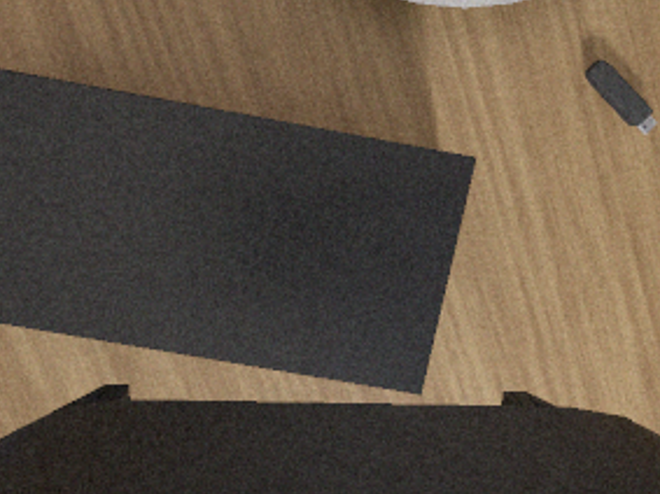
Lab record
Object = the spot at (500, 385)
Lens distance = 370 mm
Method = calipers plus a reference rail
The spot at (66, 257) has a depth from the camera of 269 mm.
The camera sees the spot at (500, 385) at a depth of 370 mm.
